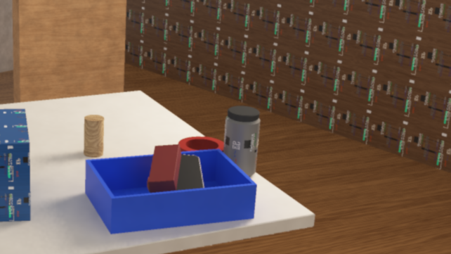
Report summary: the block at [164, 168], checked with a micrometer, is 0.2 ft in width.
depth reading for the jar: 6.8 ft
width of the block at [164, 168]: 0.2 ft
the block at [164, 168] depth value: 6.3 ft
